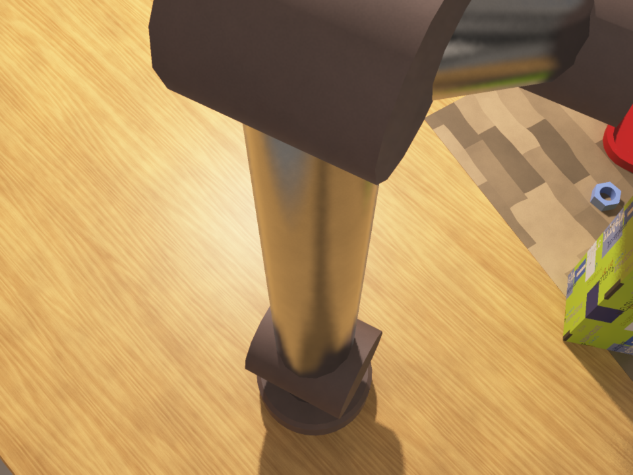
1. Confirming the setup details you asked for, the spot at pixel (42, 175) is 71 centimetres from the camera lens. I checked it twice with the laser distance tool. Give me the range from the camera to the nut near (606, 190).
approx. 69.8 centimetres
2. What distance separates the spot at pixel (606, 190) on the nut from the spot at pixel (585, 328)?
approx. 15.5 centimetres
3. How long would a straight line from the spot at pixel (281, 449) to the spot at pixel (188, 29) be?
approx. 45.2 centimetres
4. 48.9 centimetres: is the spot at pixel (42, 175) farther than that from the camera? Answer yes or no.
yes
